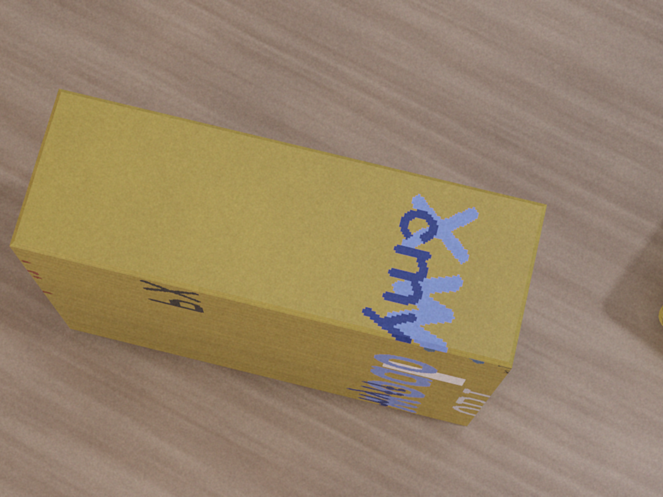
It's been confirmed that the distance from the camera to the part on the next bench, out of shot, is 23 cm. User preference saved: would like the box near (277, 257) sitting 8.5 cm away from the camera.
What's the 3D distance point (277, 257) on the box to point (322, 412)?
7.3 cm
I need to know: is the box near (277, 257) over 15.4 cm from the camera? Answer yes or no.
Yes
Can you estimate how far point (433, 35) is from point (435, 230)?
9.7 cm
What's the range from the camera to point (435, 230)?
25.1 cm
